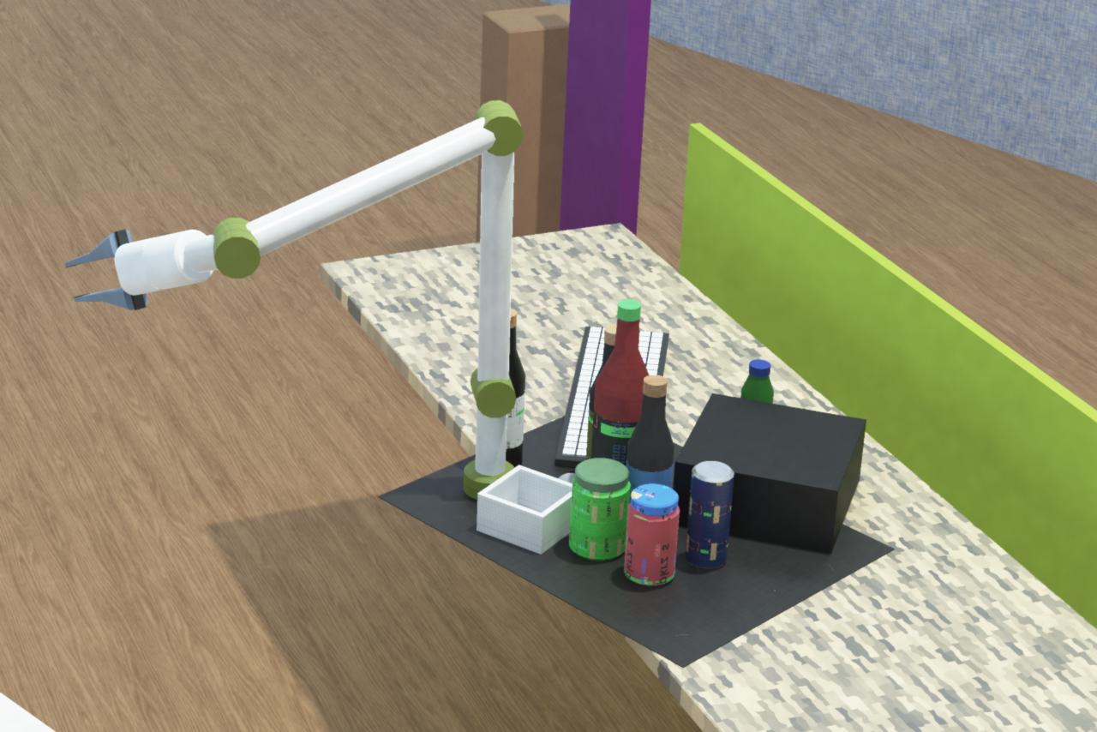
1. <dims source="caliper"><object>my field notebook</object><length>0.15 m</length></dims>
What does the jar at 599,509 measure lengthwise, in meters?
approximately 0.13 m
